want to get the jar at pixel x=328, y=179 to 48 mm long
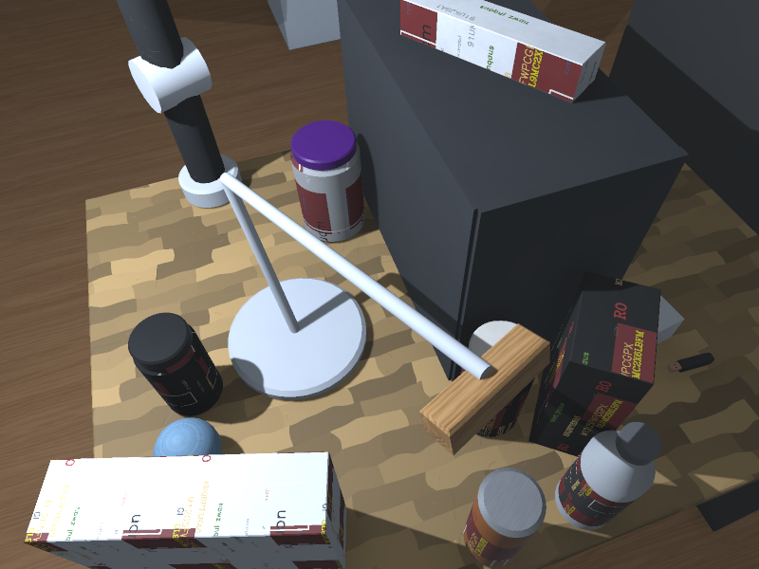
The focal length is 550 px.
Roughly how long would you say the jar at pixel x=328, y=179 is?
about 158 mm
